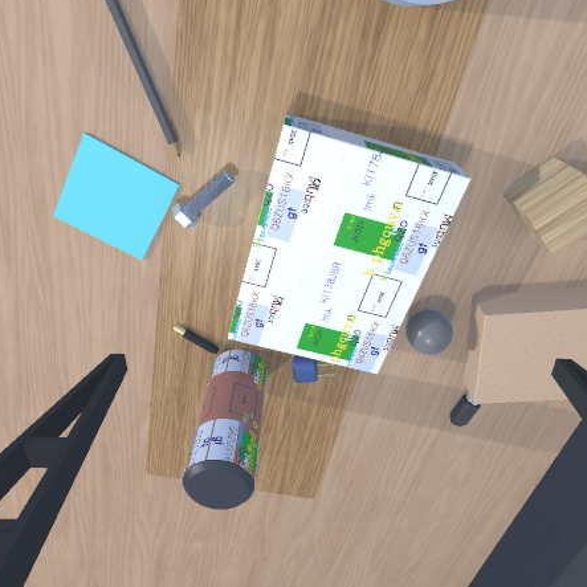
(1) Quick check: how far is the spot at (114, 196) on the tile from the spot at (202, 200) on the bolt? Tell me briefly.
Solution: About 7.4 centimetres, straight-line.
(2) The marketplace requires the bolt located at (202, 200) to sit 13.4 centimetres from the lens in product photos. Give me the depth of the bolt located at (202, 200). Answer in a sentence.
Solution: The bolt located at (202, 200) sits about 35.4 centimetres away.
